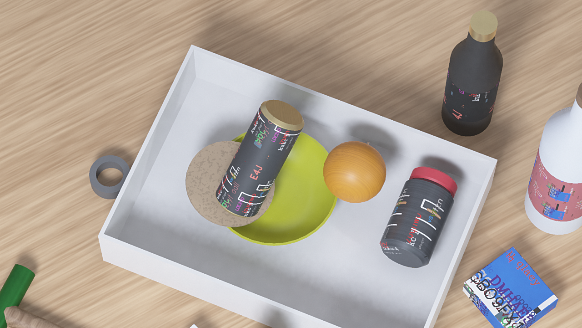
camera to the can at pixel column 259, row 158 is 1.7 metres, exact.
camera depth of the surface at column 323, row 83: 1.8 metres
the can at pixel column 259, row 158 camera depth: 1.7 metres
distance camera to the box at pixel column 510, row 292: 1.7 metres
